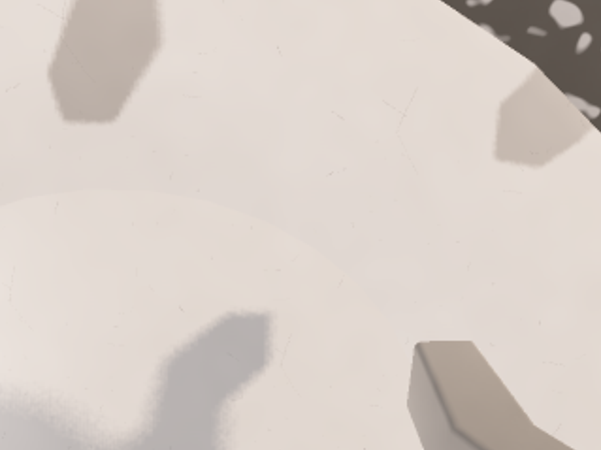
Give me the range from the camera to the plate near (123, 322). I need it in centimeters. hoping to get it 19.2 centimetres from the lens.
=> 15.7
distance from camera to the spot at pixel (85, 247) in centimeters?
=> 14.9
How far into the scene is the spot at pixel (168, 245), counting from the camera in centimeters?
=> 15.1
